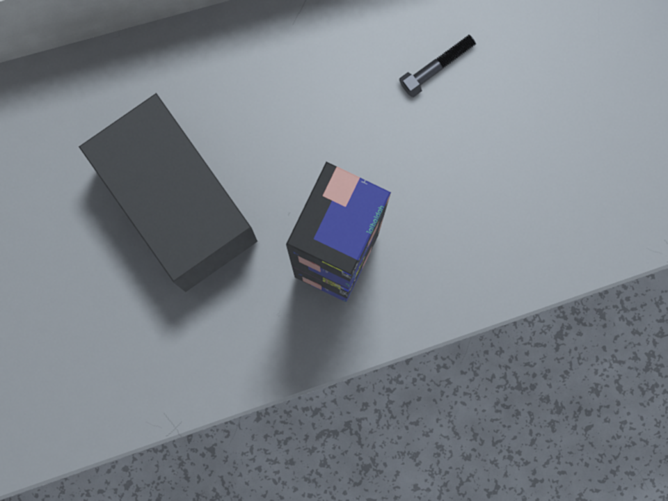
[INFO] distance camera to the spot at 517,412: 180.4 centimetres
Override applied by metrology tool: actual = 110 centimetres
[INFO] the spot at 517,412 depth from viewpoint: 110 centimetres
